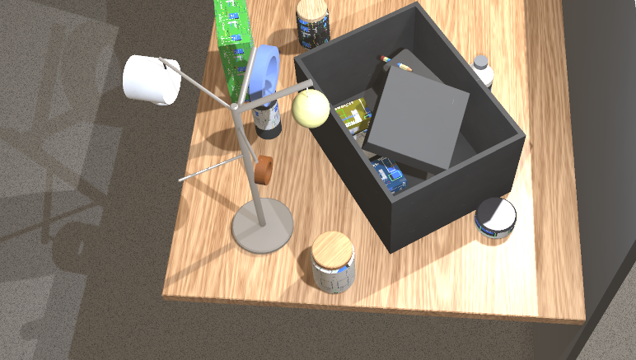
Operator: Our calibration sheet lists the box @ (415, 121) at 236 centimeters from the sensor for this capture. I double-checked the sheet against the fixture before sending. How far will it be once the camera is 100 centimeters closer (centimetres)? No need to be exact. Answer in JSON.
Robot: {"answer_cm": 136}
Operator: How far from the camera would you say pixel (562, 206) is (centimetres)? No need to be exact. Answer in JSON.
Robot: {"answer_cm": 252}
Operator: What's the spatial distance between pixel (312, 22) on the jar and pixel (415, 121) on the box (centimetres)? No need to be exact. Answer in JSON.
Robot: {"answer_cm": 59}
